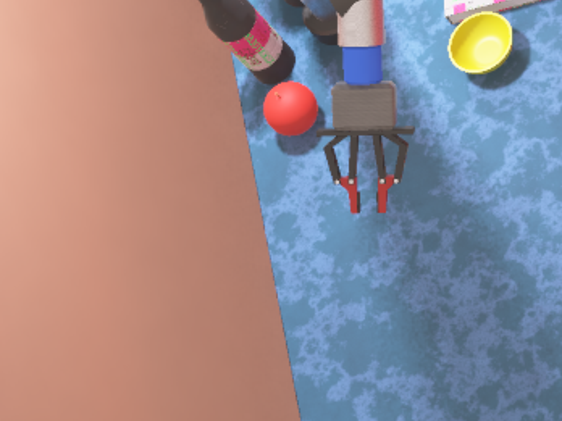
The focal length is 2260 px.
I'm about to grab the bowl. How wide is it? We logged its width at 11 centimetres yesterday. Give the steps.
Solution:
Real size ~ 11.0 cm (your figure)
There's nothing to calculate: the width is 11.0 cm.
